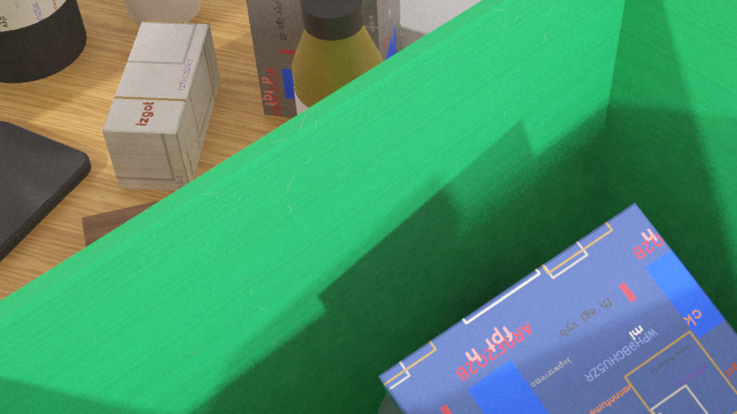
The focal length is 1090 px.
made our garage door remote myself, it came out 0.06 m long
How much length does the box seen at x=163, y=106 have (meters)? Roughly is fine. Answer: 0.11
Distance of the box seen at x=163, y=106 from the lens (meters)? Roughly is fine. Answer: 0.6
